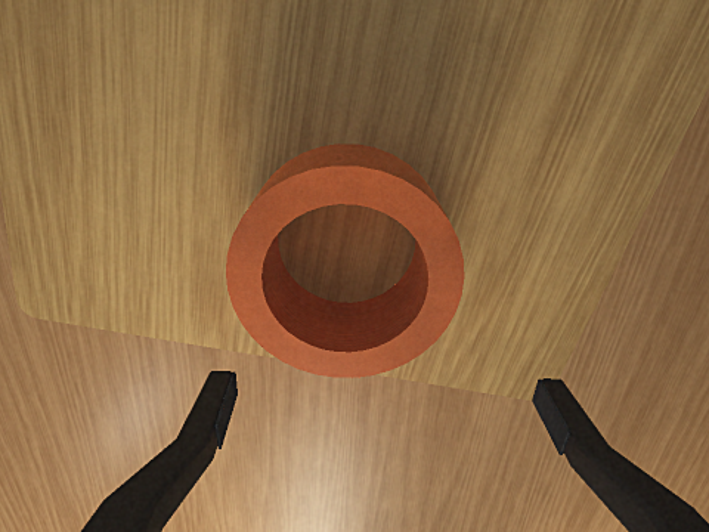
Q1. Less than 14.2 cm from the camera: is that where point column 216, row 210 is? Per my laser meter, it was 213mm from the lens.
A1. no

